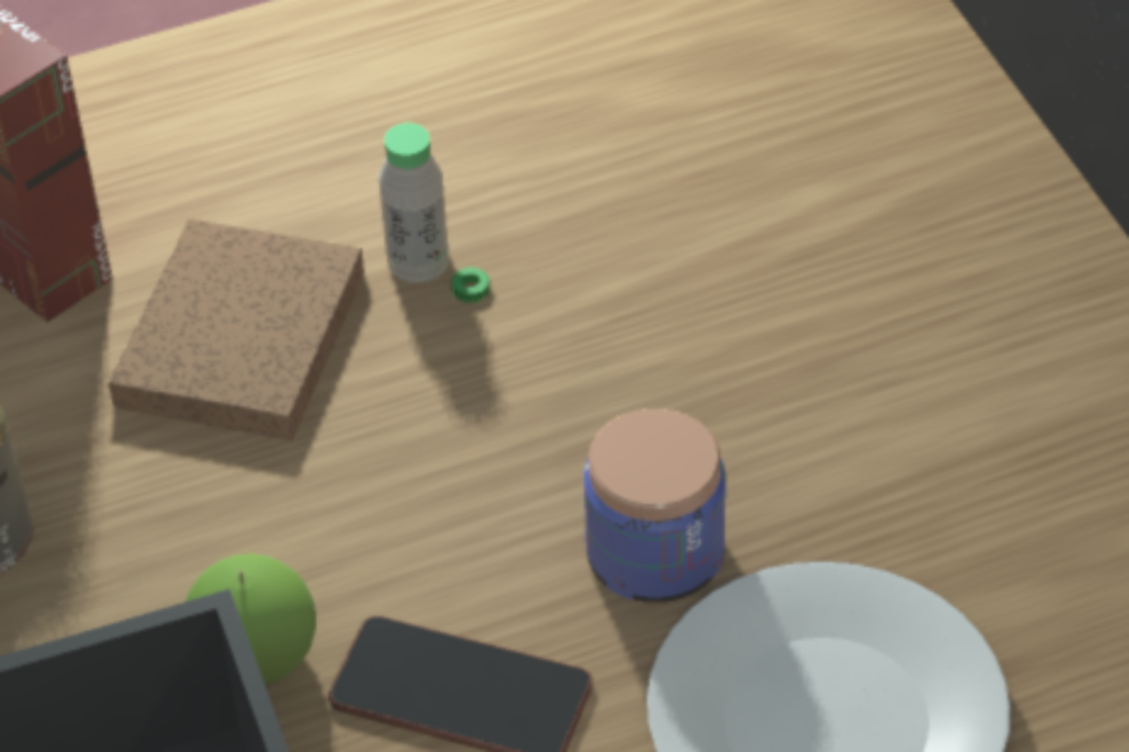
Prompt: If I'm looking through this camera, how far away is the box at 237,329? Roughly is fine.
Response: About 2 m.

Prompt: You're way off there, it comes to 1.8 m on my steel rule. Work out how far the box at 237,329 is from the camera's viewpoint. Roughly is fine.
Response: 1.8 m.

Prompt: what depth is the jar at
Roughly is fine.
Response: About 1.6 m.

